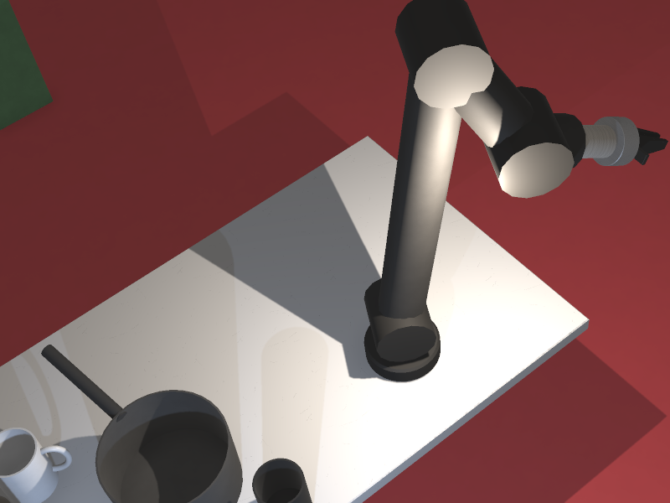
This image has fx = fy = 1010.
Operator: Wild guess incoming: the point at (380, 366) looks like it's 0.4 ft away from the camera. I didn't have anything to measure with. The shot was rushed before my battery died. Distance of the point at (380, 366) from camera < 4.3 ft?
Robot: no
